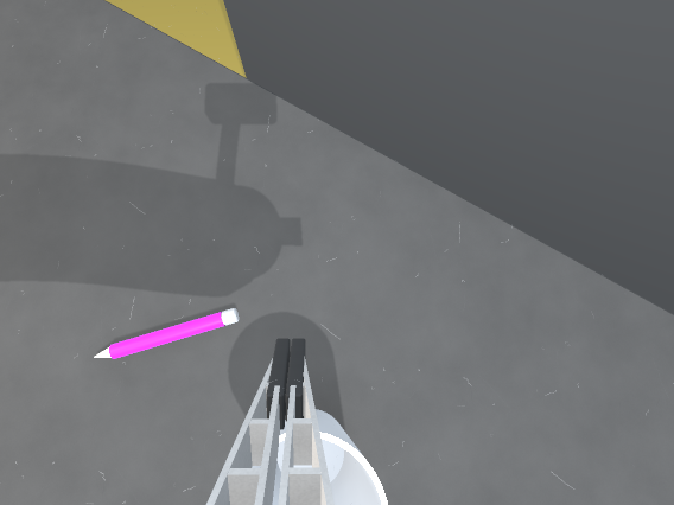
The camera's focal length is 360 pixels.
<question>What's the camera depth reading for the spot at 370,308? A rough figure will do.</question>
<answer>~31 centimeters</answer>
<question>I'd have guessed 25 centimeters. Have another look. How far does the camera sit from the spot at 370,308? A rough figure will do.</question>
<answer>~31 centimeters</answer>
